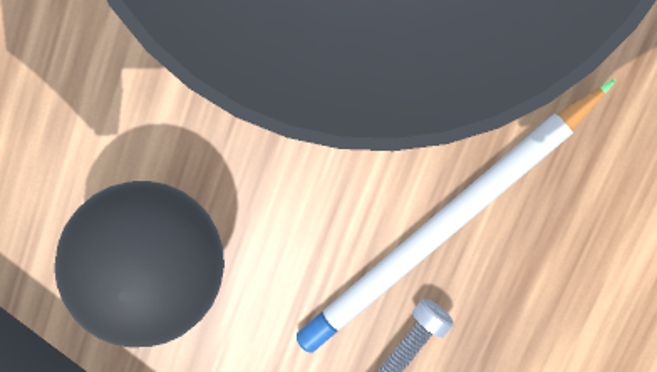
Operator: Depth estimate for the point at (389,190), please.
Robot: 233 millimetres
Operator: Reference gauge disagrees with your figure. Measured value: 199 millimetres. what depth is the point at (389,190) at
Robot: 199 millimetres
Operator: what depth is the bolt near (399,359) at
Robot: 204 millimetres
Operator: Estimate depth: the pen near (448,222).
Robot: 195 millimetres
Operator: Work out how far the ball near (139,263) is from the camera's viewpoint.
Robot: 166 millimetres
